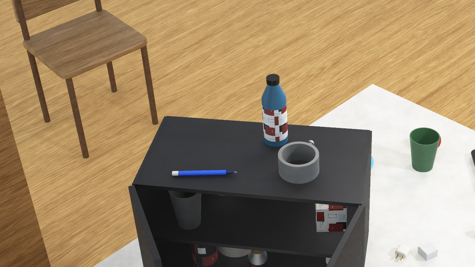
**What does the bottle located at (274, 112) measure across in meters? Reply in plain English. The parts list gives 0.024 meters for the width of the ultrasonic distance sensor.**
The span of the bottle located at (274, 112) from edge to edge is 0.06 meters.

